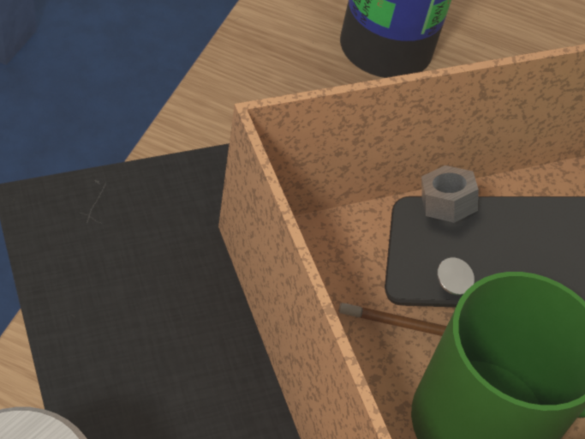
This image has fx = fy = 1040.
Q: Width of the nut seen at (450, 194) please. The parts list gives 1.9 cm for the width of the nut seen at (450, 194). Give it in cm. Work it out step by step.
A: Physical span = 1.9 cm, as given
No estimate is needed, so the answer is 1.9 cm.
